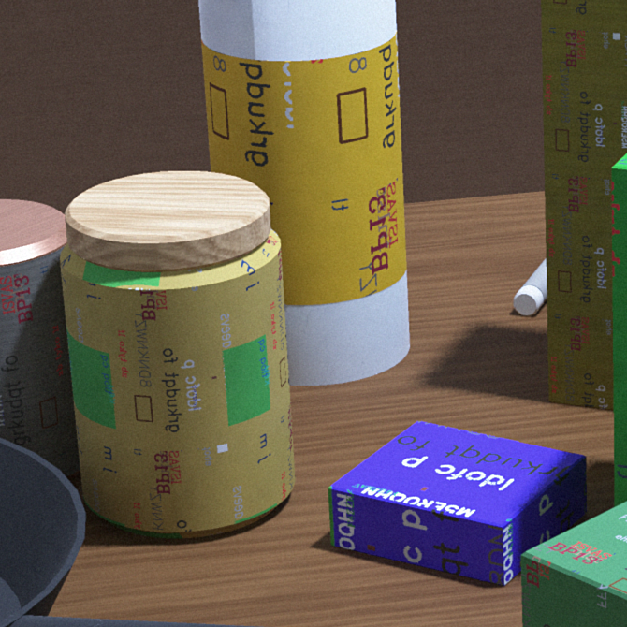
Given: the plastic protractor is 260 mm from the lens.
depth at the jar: 1042 mm.
